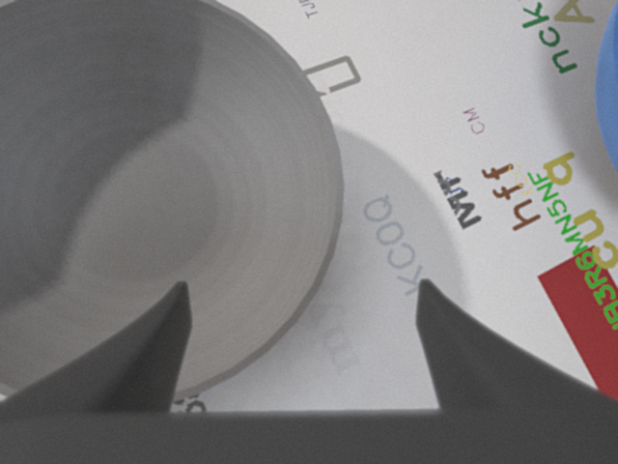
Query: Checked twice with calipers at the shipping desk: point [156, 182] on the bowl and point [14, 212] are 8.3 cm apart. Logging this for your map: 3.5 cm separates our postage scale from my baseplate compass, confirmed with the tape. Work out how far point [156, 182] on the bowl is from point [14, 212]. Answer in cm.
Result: 8.3
